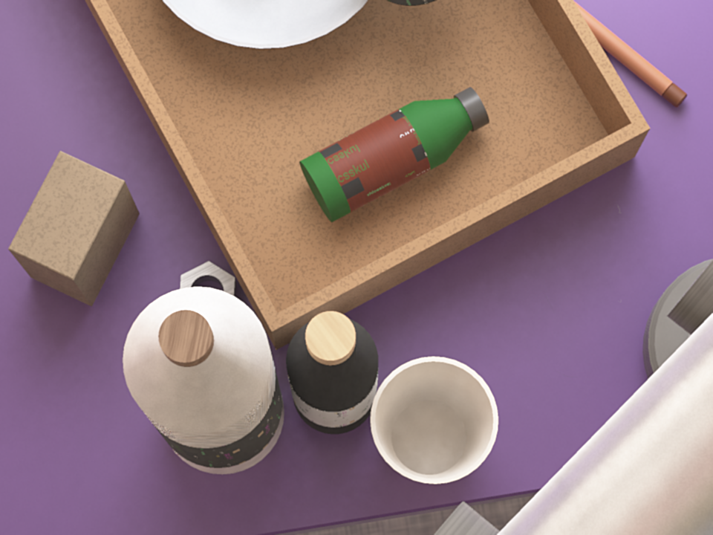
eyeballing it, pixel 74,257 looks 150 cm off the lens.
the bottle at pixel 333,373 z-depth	119 cm
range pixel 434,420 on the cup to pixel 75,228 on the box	29 cm
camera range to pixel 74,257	130 cm
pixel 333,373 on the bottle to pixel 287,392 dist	19 cm
